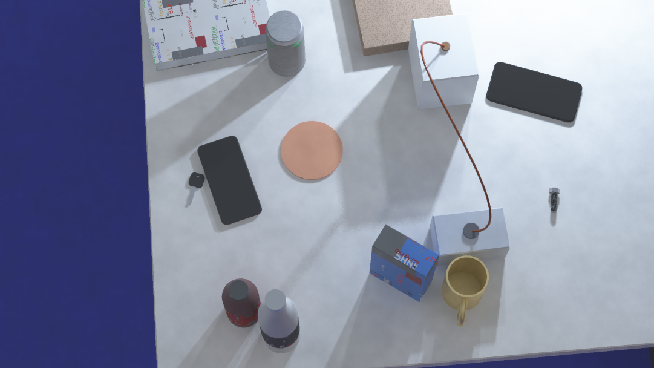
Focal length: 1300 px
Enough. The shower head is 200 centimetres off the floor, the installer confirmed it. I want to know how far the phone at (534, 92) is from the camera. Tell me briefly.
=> About 217 centimetres from the camera.
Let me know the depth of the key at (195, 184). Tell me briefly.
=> About 213 centimetres from the camera.
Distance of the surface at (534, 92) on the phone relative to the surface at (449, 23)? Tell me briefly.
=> Around 20 centimetres.
